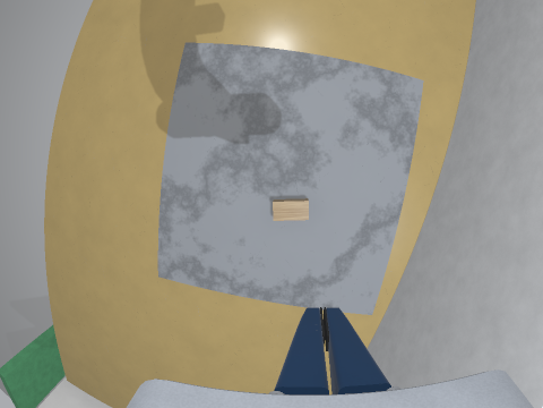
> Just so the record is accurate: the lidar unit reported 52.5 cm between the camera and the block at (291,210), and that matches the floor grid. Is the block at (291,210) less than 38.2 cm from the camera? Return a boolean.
false
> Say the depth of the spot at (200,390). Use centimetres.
8.5 cm
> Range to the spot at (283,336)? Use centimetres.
60.9 cm
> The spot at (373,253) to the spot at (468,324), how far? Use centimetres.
53.2 cm
